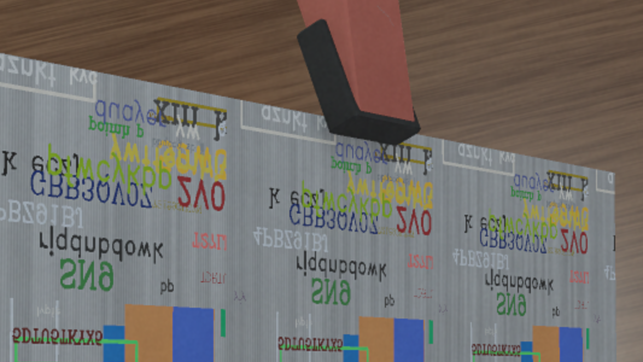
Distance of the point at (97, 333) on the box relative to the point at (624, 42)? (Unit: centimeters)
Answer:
It comes to 46.2 cm.
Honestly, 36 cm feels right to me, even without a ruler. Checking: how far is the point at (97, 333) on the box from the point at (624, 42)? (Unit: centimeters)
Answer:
Straight line: 46.2 cm.
